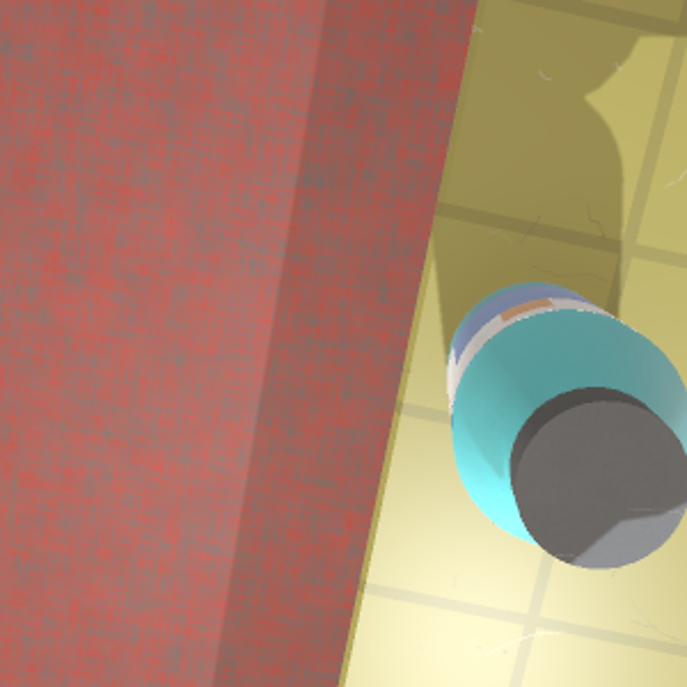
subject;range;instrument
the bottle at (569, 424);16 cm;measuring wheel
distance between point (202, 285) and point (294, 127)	20 cm
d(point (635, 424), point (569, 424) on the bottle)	1.1 cm
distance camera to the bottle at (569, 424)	16 cm
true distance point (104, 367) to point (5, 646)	38.3 cm
